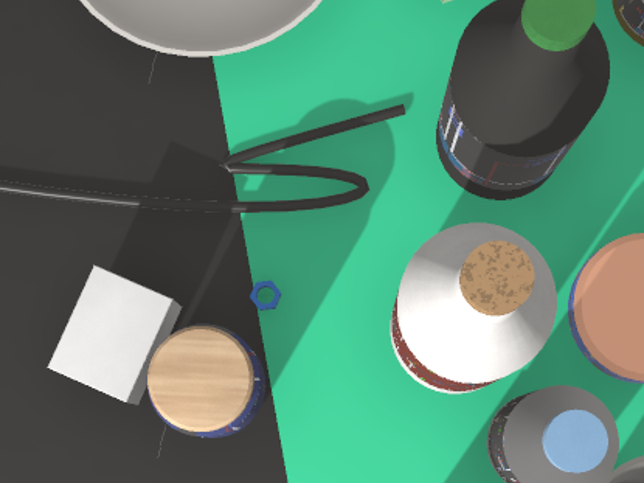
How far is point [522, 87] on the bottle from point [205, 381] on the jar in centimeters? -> about 24.2 cm
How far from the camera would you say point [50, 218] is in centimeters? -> about 102.2 cm
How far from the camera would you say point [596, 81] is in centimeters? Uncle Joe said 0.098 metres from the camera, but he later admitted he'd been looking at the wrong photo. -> about 81.9 cm
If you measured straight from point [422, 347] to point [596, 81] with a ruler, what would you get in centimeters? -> about 15.1 cm
